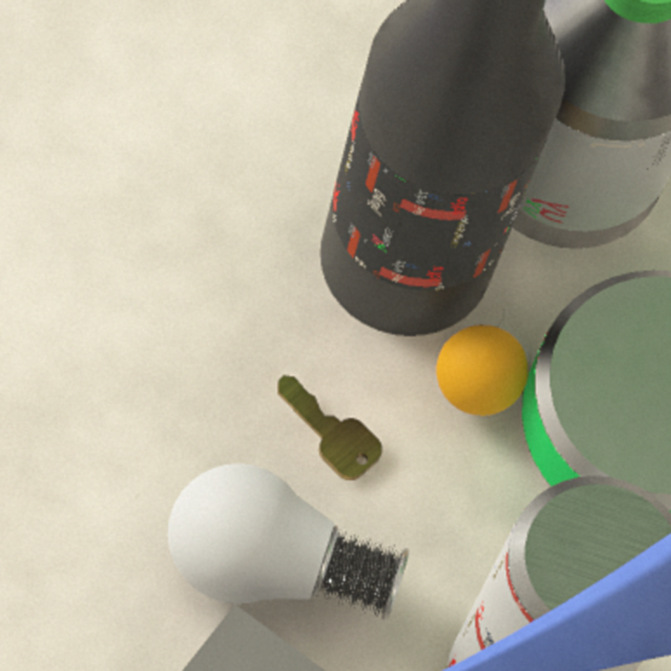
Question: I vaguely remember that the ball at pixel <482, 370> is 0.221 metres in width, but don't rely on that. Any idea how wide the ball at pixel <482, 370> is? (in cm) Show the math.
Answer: Depth ≈ 102.8 cm
Edges: (437, 370), (527, 370)
Size in pixels = 527 - 437 = 90 px
Focal length ≈ 3080 px
True size = depth × size in pixels / focal length = 102.8 × 90 / 3080 = 3.0 cm
